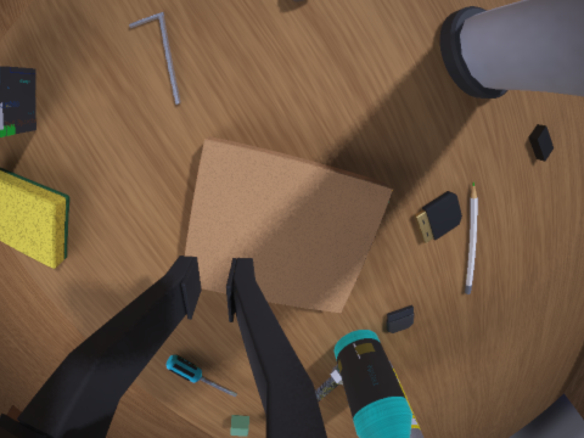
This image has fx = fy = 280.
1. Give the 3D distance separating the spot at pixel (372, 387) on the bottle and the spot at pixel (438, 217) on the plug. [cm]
About 17.2 cm, straight-line.
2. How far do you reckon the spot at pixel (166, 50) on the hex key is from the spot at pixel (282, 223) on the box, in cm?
Somewhere around 16.6 cm.
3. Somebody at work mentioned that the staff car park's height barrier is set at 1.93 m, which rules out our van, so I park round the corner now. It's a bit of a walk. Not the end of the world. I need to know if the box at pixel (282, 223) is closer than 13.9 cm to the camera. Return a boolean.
False
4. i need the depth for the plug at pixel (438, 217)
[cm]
Around 25.1 cm.
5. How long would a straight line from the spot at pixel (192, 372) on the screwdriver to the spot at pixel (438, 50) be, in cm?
About 42.1 cm, straight-line.
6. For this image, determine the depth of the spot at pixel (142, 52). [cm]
I'd estimate 17.9 cm.
